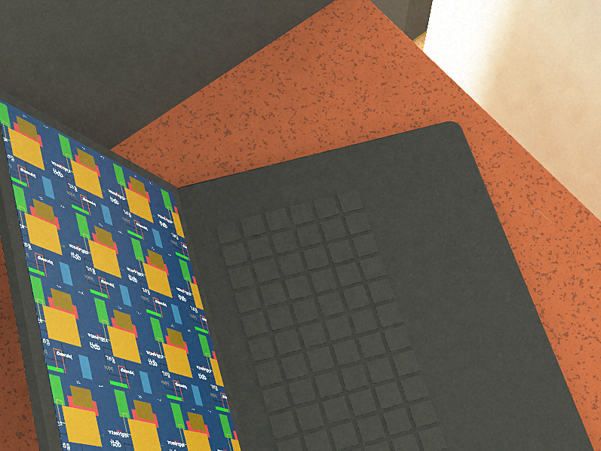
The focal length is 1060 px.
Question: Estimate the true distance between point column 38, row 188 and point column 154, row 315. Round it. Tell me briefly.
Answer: They're about 5in apart.

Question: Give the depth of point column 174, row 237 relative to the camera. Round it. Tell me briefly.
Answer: 30in from the camera.

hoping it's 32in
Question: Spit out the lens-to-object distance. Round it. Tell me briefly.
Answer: It's 30in away.

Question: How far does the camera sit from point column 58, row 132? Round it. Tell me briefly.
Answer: Around 27in.

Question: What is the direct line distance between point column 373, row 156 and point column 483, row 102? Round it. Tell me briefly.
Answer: Roughly 13in.

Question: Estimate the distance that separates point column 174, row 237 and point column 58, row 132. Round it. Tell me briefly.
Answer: About 5in.

